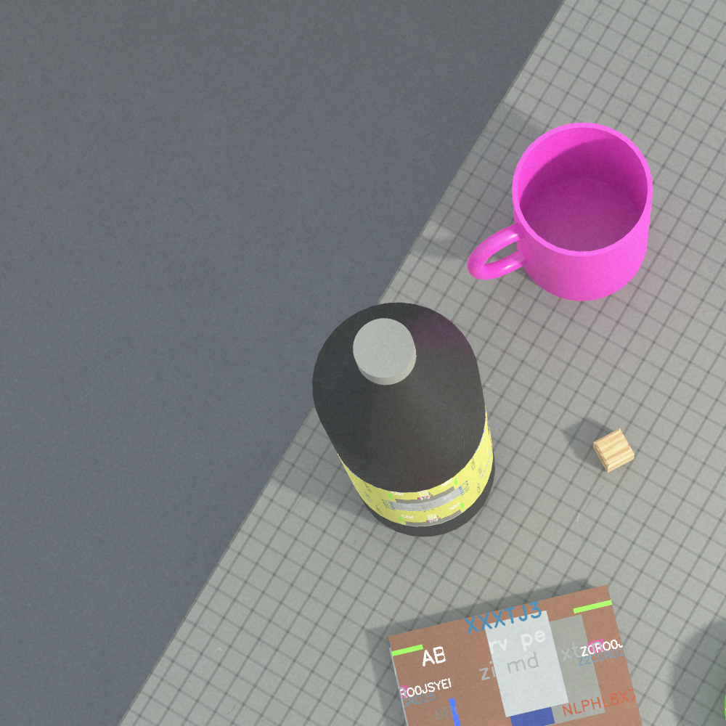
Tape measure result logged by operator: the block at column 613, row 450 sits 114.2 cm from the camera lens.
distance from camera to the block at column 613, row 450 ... 114.2 cm
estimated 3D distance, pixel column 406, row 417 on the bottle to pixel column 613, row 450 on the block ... 22.4 cm
